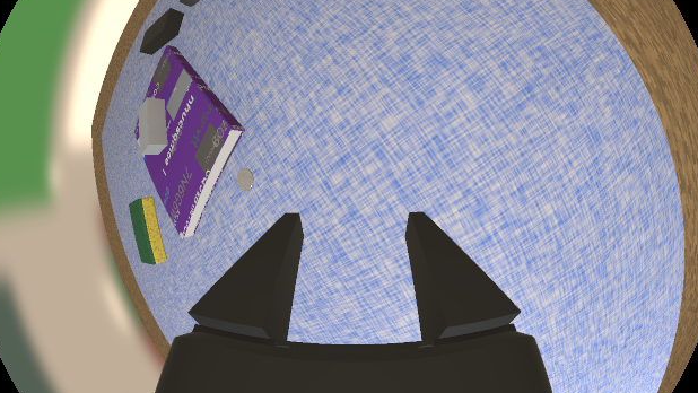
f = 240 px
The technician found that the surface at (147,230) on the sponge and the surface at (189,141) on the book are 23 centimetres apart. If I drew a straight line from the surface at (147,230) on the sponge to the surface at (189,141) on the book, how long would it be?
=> 23 centimetres
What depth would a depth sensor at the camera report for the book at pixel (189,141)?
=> 25.7 centimetres
